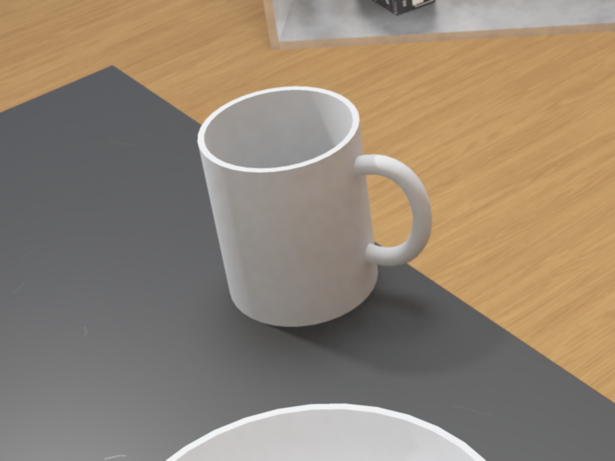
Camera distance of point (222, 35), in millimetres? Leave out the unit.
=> 2501
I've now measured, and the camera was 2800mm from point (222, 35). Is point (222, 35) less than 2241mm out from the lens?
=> No.
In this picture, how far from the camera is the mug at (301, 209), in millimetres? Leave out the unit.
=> 678
